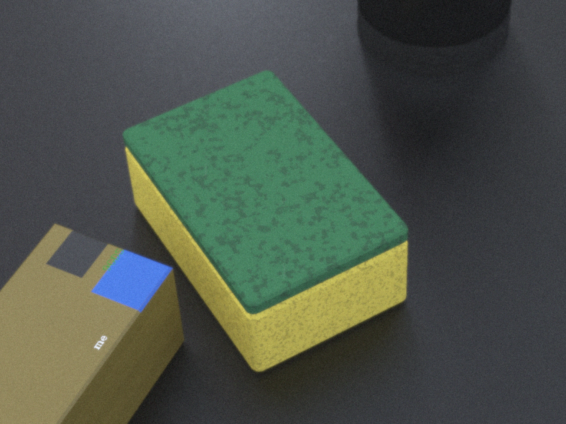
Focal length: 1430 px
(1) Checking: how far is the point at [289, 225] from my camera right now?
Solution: Maybe 45.4 centimeters.
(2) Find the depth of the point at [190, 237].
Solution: About 46.3 centimeters.
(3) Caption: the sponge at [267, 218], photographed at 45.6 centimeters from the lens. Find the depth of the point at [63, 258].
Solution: Depth: 44.6 centimeters.
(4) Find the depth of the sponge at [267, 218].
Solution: It's 45.6 centimeters away.
